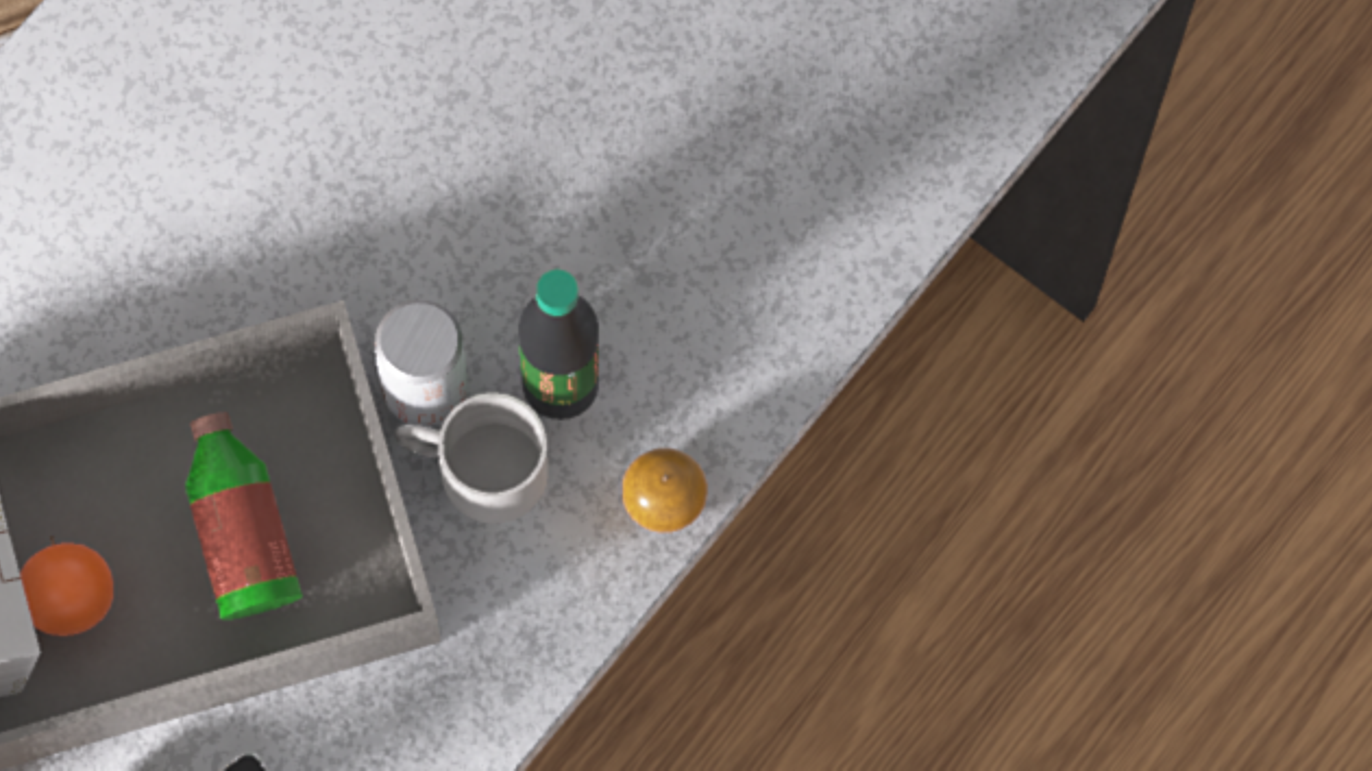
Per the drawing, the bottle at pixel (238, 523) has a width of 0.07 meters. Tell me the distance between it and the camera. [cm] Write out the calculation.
Actual span ~ 7.0 cm (as stated)
Edges: (197, 524), (275, 502)
Span in pixels = sqrt((275 - 197)**2 + (524 - 502)**2) = 81 px
Focal length ~ 4520 px
Depth = focal length * actual span / span in pixels = 4520 * 7.0 / 81 = 390.6 cm
